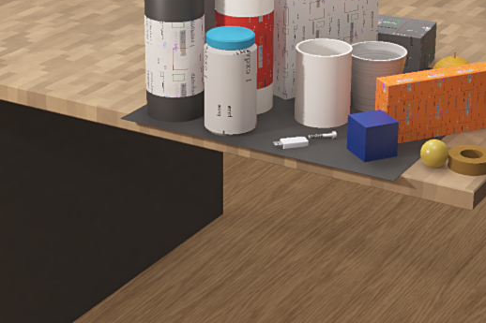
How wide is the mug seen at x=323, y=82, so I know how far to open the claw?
8 cm
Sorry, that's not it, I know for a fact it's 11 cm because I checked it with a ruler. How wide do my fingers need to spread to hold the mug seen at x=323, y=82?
11 cm
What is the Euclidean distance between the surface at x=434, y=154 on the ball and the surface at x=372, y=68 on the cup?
30 cm
